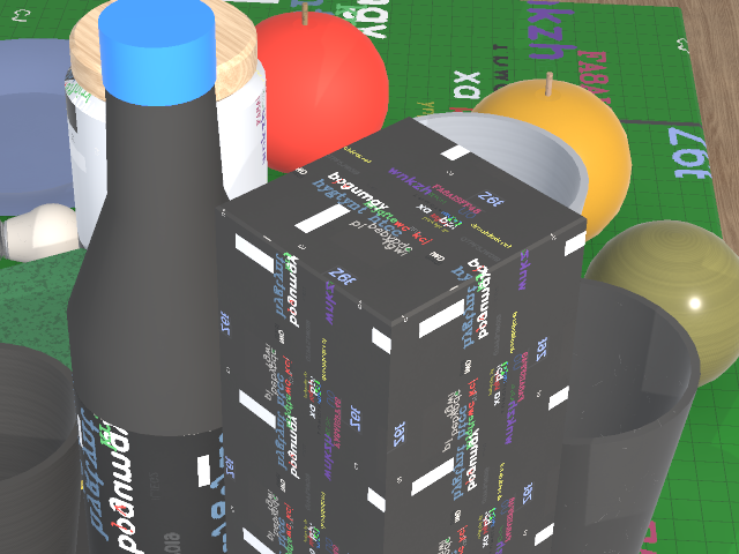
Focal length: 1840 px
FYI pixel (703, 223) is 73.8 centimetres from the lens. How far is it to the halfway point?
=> 36.9 centimetres
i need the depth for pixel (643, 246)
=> 62.3 centimetres
